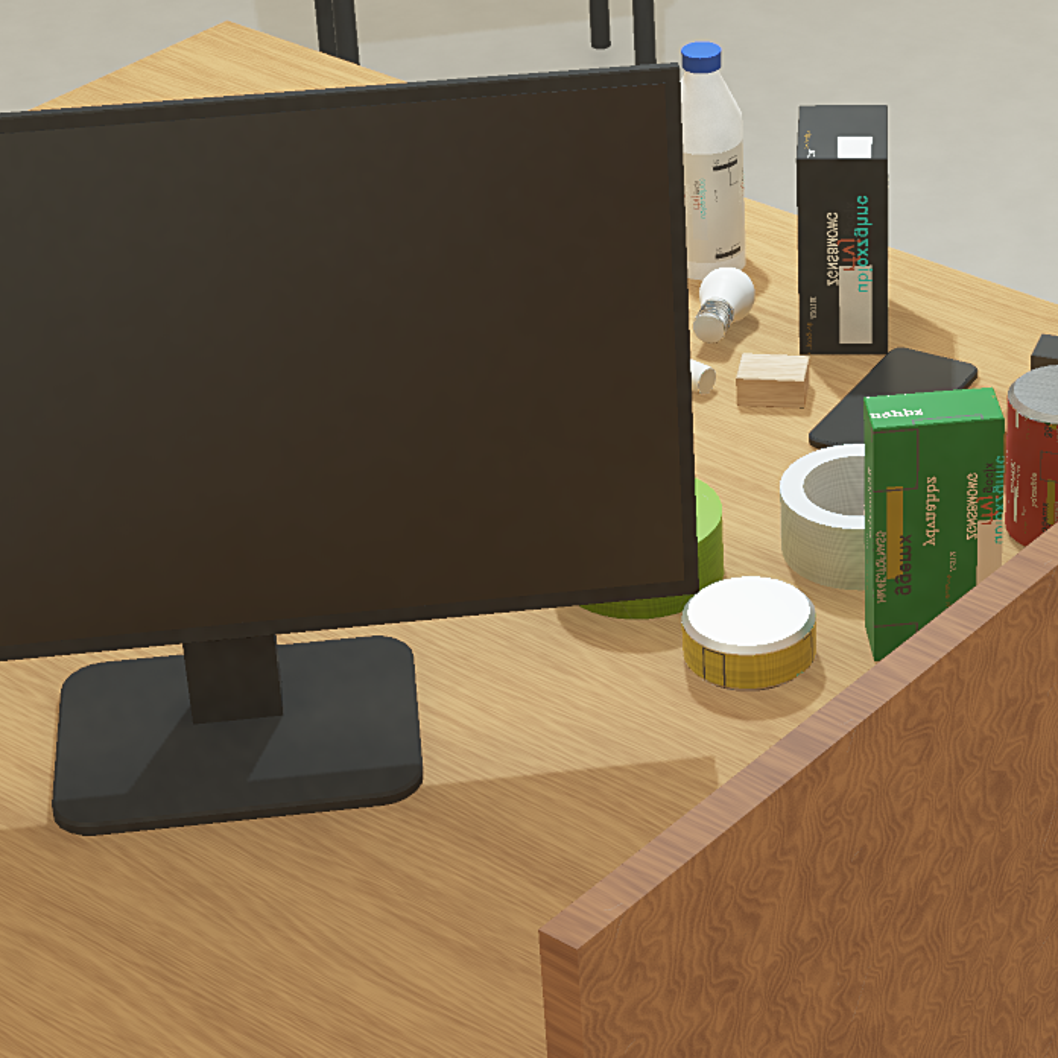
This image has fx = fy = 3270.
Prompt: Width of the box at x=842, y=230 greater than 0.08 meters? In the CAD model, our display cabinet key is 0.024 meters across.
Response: Nope

